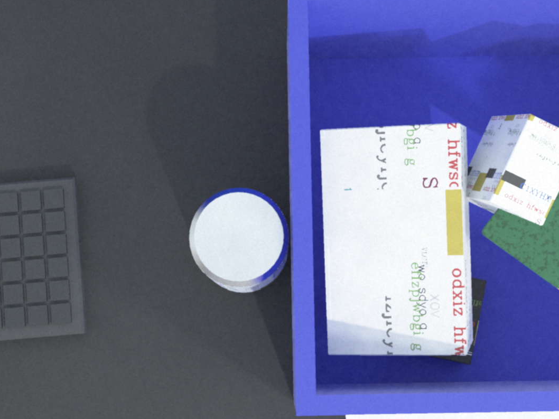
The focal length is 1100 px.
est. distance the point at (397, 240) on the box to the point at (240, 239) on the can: 11.7 centimeters
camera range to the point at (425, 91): 93.4 centimeters
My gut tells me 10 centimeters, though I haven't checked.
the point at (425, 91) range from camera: 93.4 centimeters
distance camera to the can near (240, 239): 81.2 centimeters
